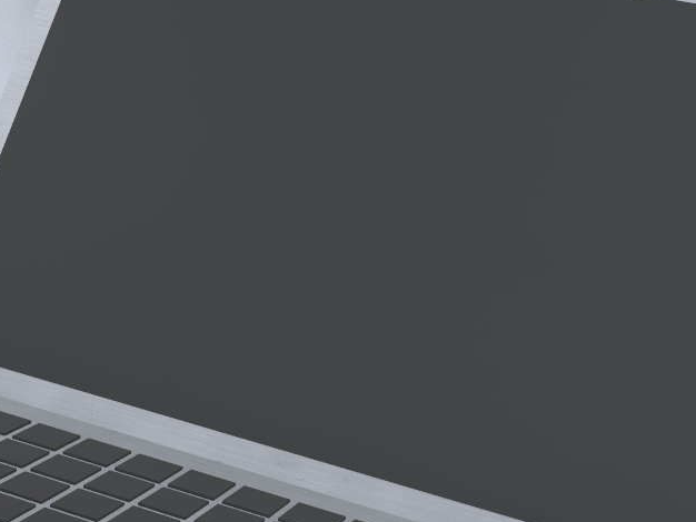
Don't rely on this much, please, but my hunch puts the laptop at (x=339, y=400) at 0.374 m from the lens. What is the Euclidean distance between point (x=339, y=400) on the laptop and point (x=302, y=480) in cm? Around 2.8 cm
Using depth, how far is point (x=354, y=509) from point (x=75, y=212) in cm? Around 15.1 cm
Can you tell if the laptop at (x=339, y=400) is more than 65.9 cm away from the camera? No
